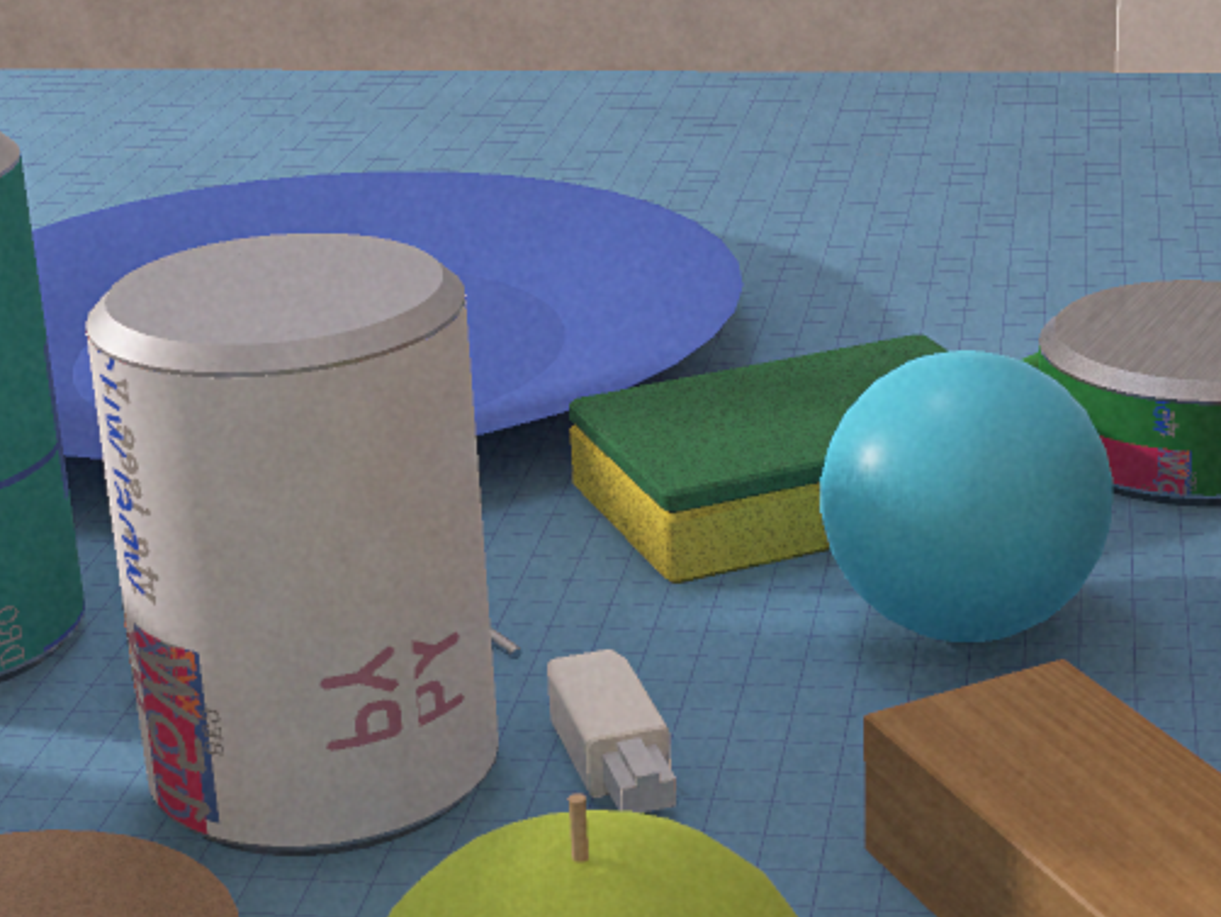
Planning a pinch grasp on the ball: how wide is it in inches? 2.6 inches
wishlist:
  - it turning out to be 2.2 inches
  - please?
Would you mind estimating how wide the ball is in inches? 2.6 inches
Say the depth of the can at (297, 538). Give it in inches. 18.4 inches
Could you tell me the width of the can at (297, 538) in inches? 2.8 inches
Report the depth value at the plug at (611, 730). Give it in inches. 20.1 inches
